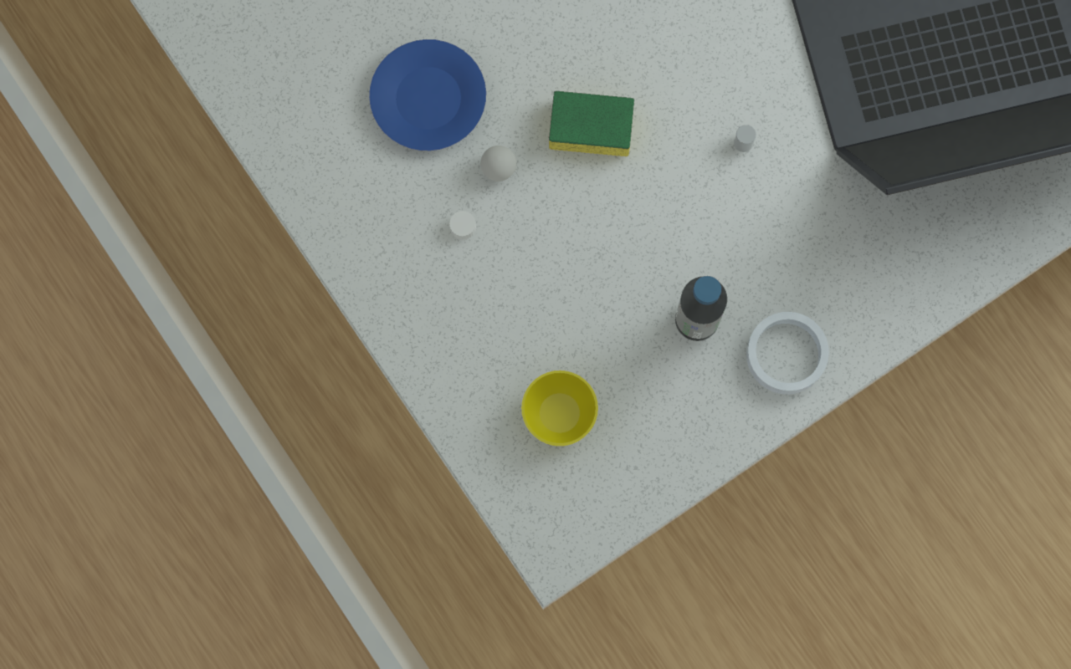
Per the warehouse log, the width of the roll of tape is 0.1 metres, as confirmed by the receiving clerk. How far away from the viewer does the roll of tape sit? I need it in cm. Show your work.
Physical size ≈ 10.0 cm, as given
Edges: (758, 381), (816, 323)
Size in the image = √((816 − 758)² + (381 − 323)²) = 82 px
Focal length ≈ 1990 px
Depth = focal length × physical size ÷ size in the image = 1990 × 10.0 ÷ 82 = 242.7 cm
